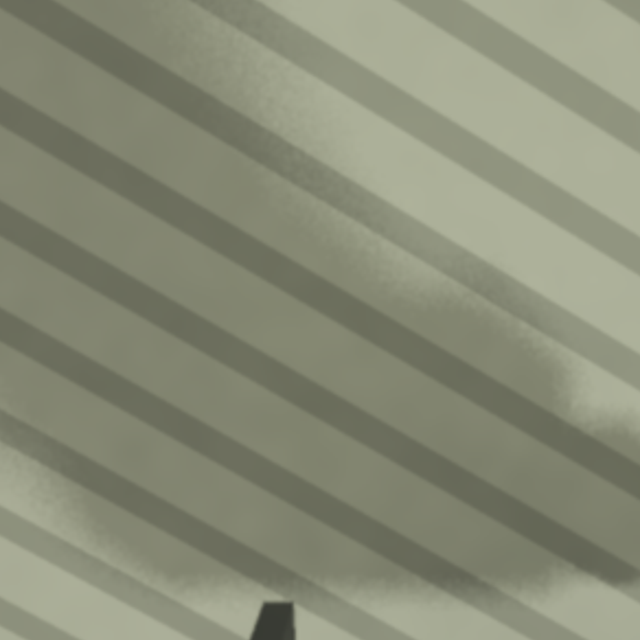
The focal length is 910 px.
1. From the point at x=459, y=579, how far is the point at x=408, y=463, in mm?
28
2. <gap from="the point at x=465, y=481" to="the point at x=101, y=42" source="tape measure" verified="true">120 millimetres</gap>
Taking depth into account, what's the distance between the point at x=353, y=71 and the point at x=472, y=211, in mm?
37
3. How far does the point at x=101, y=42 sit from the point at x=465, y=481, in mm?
120
